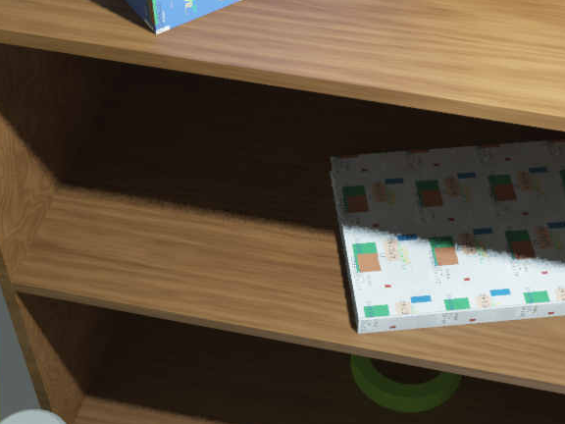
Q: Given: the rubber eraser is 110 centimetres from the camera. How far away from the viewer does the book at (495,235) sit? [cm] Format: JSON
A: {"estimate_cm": 77.7}
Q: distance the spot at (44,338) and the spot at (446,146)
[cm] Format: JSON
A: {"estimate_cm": 35.1}
